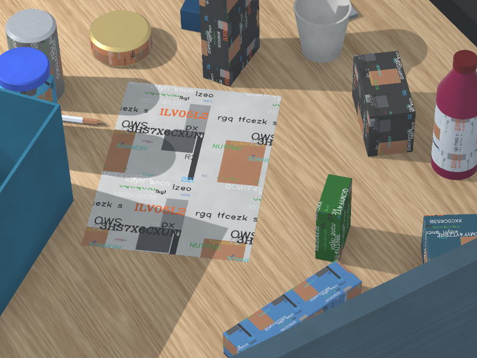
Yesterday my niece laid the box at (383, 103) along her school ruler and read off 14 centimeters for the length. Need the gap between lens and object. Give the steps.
Actual size = 14.0 cm (from the question)
Edge pixels: (371, 54), (396, 153)
Apparent size = sqrt((396 - 371)^2 + (153 - 54)^2) = 102 px
Focal length ≈ 1700 px
Distance = focal length * actual size / apparent size = 1700 * 14.0 / 102 = 233.3 cm
